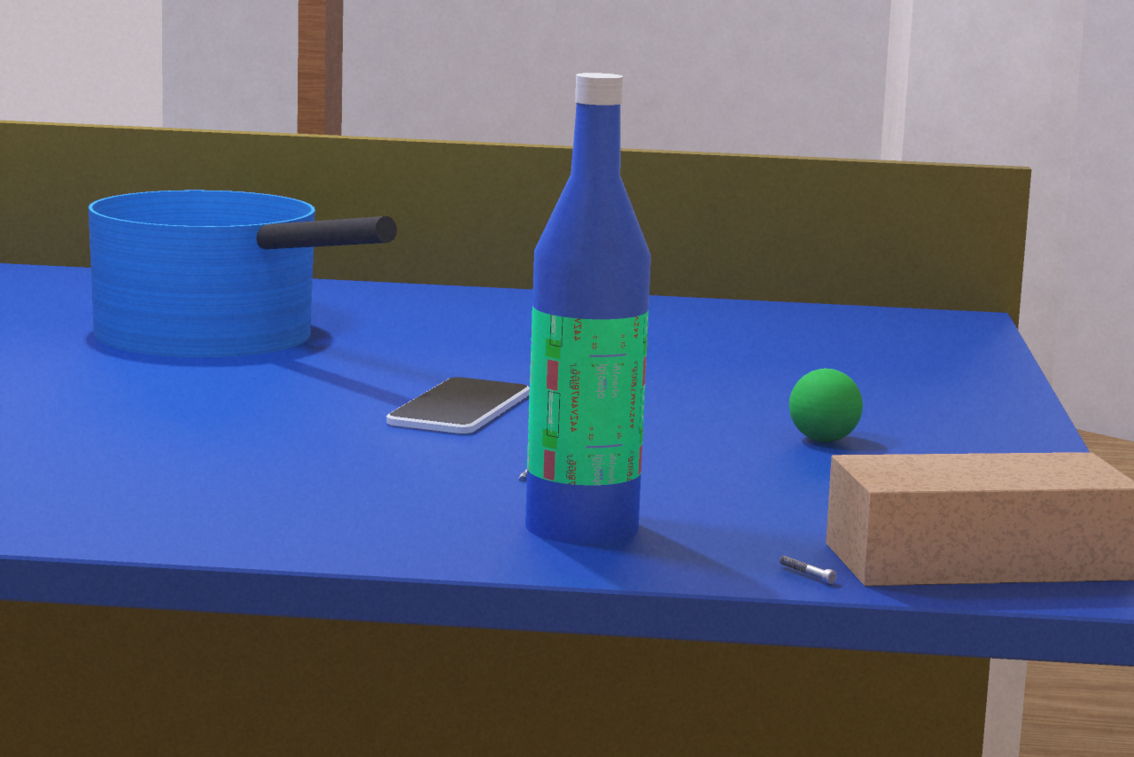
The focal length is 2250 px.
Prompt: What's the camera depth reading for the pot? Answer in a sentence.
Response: That's 1.93 meters.

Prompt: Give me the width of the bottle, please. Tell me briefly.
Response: roughly 0.07 meters

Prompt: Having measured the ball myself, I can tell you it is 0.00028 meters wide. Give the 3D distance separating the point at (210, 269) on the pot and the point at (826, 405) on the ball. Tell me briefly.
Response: Roughly 0.56 meters.

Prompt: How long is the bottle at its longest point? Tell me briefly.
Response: Maybe 0.3 meters.

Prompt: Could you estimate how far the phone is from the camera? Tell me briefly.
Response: 1.78 meters from the camera.

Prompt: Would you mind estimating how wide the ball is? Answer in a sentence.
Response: It looks closer to 0.06 meters, so I'd double-check that 0.00028 meters.

